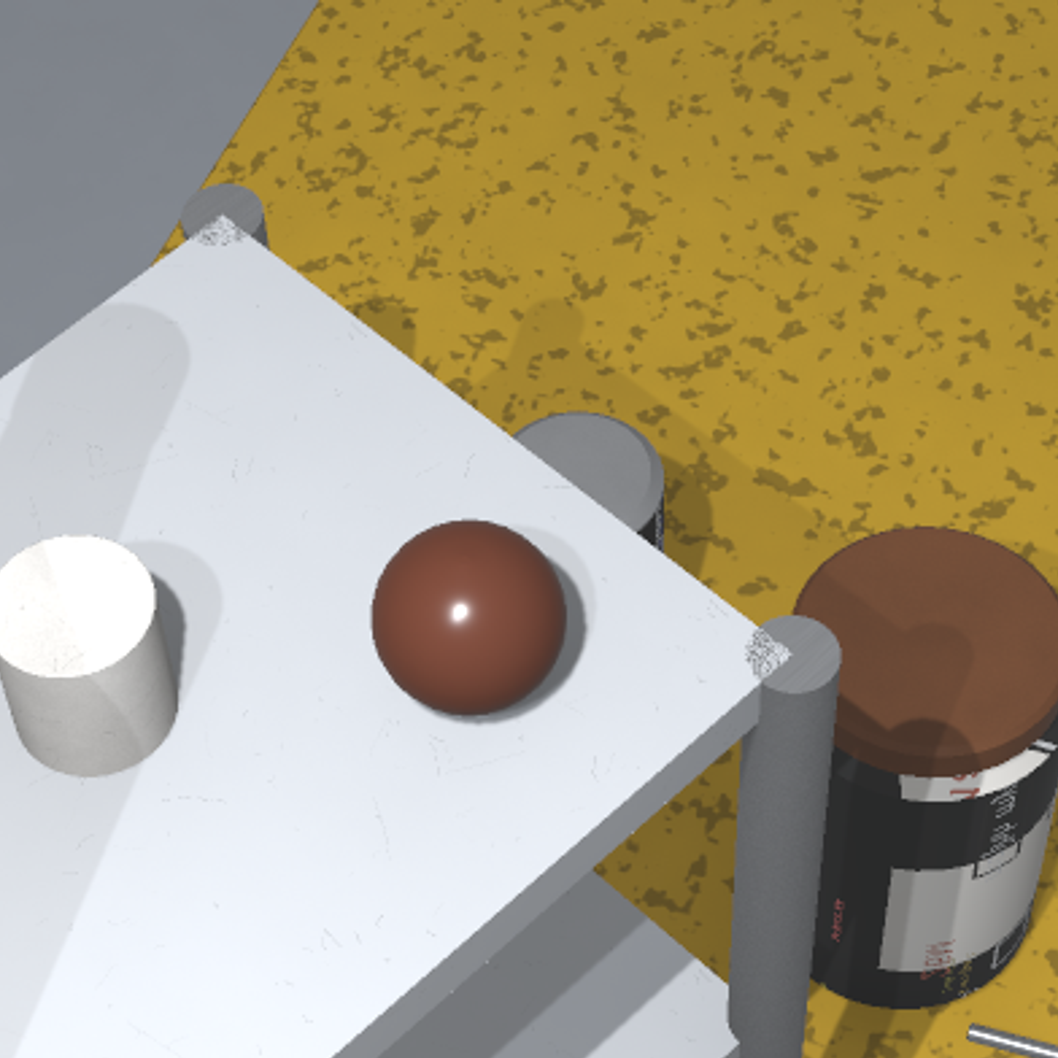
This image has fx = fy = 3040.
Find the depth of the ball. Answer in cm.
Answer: 59.7 cm, roughly.
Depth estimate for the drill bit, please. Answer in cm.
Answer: Estimated at 93.7 cm.
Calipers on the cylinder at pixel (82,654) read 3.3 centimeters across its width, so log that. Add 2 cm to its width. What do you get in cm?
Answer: Going by the figure you gave, it's 5.3 cm.
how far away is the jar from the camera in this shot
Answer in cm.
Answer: It's 82.8 cm away.
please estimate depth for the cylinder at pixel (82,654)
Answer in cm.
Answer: The depth is 59.3 cm.
